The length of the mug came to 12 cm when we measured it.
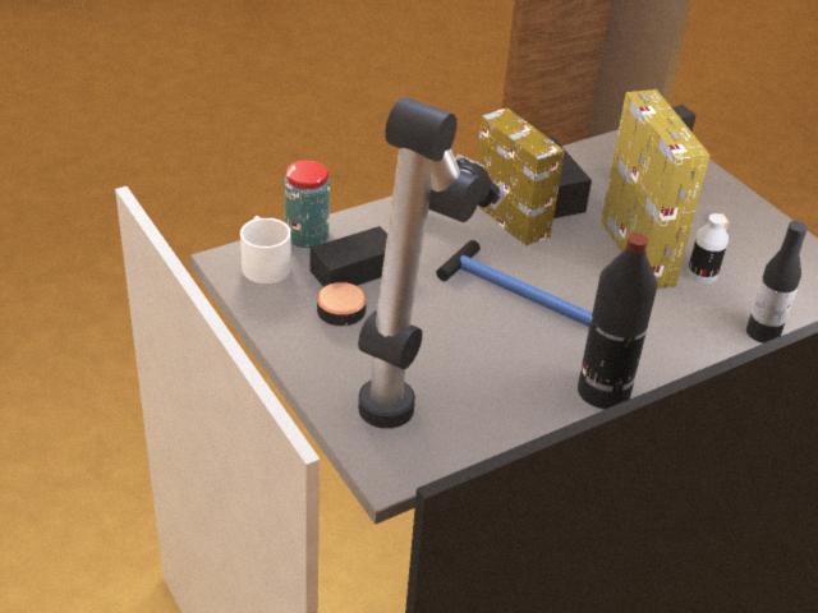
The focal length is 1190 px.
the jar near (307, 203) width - 8 cm
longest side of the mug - 12 cm
